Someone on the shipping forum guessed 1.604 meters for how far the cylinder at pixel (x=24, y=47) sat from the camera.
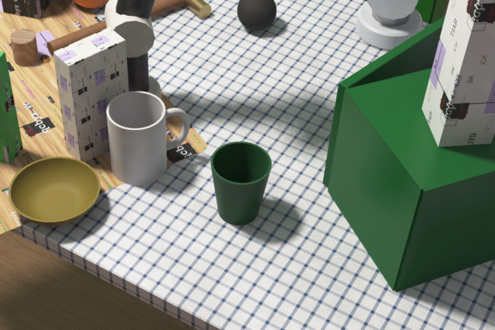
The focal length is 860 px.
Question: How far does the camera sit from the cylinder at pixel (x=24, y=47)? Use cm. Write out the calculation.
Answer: Actual size ≈ 5.8 cm
Opposite edges: (21, 28), (27, 66)
Size in the image = √((27 - 21)² + (66 - 28)²) = 38 px
Distance = focal length · actual size / size in the image = 860 · 5.8 / 38 = 131.3 cm
